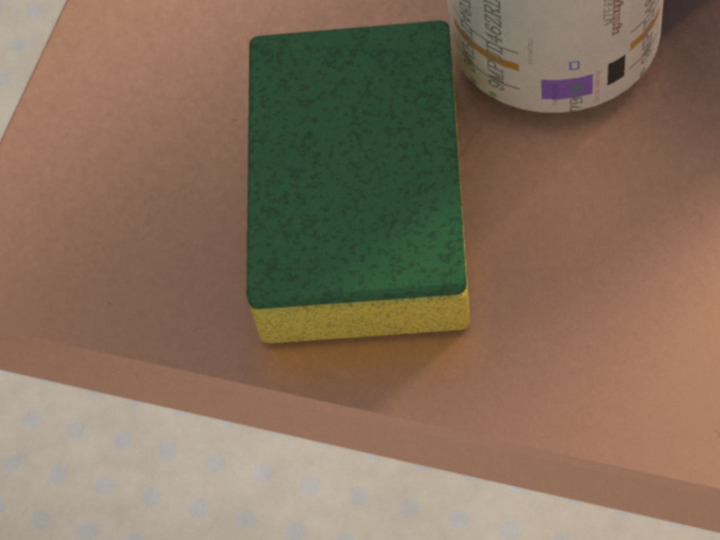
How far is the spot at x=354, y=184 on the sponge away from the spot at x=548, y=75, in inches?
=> 2.9 inches
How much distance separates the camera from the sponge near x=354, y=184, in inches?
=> 20.6 inches
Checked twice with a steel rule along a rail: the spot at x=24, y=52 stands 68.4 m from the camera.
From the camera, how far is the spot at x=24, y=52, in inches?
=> That 68.4 m doesn't fit this picture. I'd estimate 68.4 inches.
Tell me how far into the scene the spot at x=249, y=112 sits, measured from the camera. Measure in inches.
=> 21.4 inches
